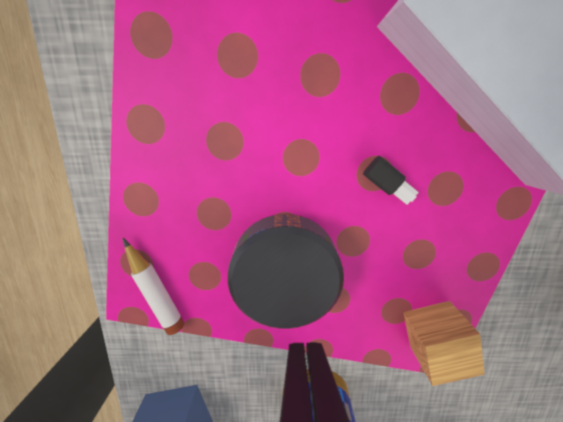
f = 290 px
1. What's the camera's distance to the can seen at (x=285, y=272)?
0.202 m or so.
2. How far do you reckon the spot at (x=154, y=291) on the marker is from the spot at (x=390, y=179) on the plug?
Somewhere around 0.201 m.
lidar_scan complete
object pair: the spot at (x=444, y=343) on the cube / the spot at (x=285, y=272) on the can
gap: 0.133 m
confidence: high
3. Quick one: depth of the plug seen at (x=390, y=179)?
The depth is 0.207 m.
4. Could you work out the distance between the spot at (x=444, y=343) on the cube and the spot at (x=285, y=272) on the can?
I'll go with the given 0.133 m.
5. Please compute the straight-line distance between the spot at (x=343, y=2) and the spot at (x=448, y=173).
It comes to 0.14 m.
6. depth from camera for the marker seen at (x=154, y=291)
It's 0.231 m away.
